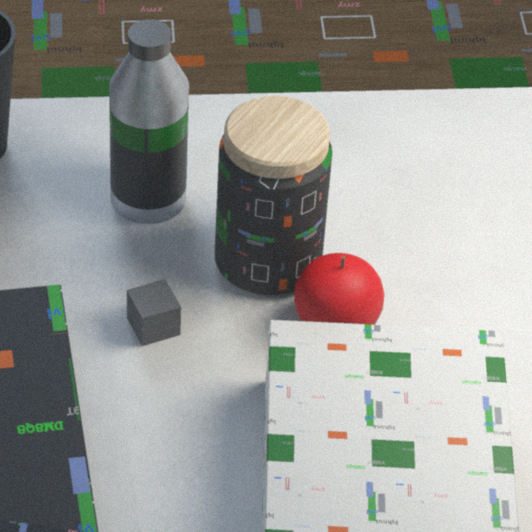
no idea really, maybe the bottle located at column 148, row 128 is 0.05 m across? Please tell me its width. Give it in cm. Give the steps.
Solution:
Distance from the camera: about 146.2 cm
Edge pixels: (109, 121), (188, 121)
Span in pixels = 188 - 109 = 79 px
Focal length: about 2050 px
Real span = distance from the camera * span in pixels / focal length = 146.2 * 79 / 2050 = 5.6 cm
